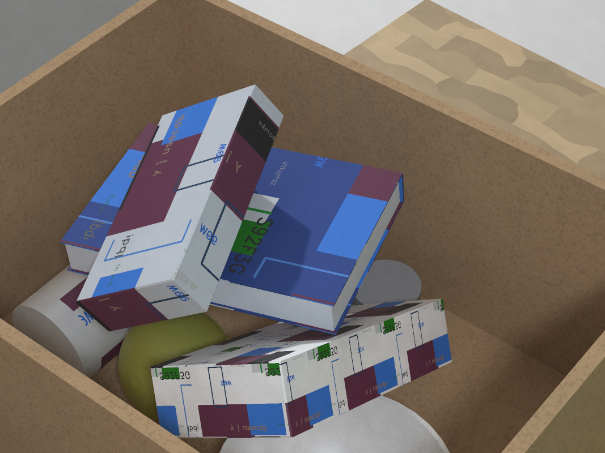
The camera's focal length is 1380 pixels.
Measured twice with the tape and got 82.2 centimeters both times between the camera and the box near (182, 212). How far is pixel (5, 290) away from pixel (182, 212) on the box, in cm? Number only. 24
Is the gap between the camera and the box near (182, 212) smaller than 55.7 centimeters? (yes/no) no
